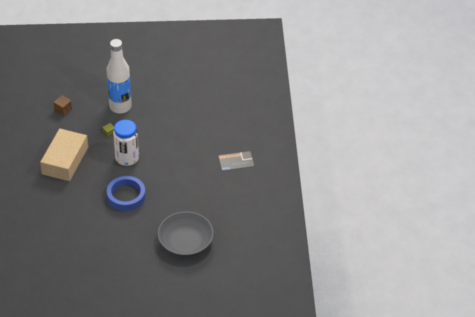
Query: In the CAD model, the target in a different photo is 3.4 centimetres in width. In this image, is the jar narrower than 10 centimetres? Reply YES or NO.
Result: YES
